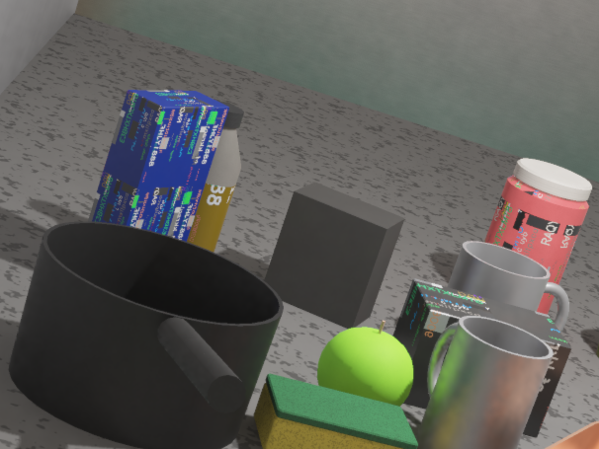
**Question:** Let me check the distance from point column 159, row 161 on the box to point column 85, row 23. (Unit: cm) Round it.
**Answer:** 104 centimeters.

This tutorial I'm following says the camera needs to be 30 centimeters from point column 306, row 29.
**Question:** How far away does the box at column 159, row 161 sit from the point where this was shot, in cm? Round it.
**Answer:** 148 centimeters.

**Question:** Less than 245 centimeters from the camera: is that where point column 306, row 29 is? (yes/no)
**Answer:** No.

